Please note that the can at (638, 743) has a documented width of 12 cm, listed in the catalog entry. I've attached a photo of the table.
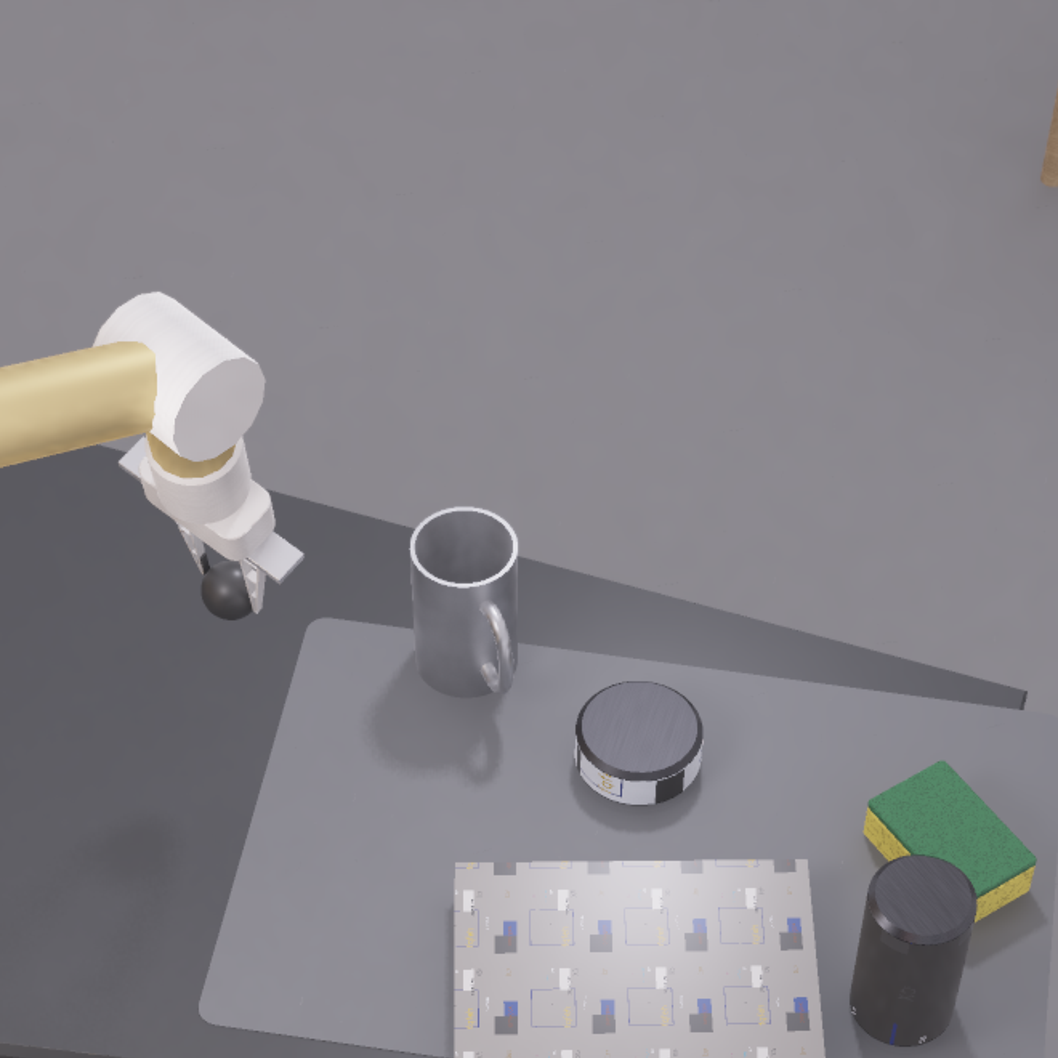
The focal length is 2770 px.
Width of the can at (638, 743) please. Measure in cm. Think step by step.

Physical span ~ 12.0 cm (given)
There's nothing to calculate: the width is 12.0 cm.
